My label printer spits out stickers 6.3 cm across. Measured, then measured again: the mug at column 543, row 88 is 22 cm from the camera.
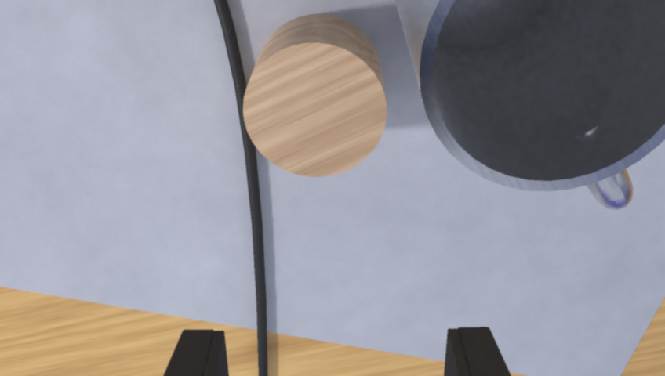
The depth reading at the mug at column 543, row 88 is 22 cm.
